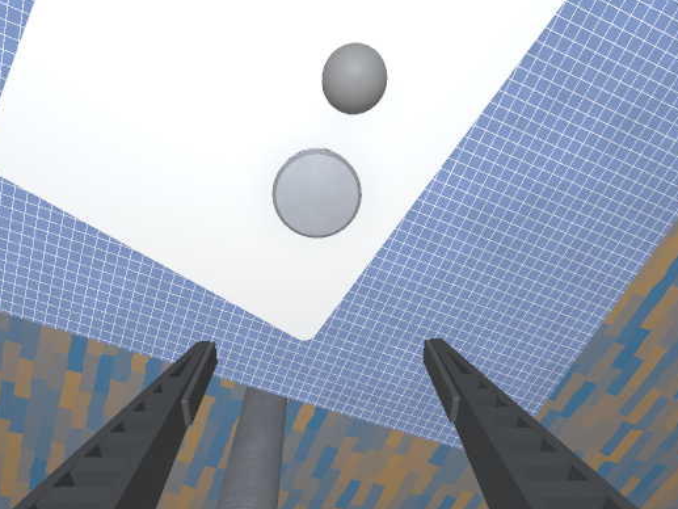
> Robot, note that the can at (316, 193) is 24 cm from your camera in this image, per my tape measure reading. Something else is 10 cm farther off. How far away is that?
34 cm
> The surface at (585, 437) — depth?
104.8 cm
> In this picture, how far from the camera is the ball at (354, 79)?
20.1 cm
